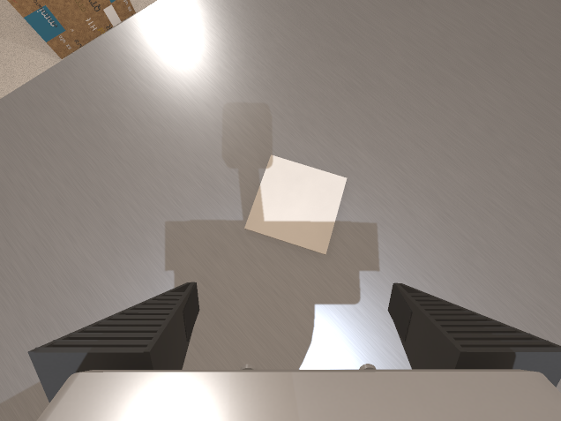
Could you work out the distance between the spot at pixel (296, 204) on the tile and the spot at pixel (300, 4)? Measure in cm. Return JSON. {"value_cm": 26.3}
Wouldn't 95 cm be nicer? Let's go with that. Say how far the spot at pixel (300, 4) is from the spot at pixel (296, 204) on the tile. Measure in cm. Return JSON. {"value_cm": 26.3}
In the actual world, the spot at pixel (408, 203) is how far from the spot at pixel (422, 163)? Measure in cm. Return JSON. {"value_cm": 4.9}
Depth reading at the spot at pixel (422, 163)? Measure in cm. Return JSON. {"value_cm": 30.5}
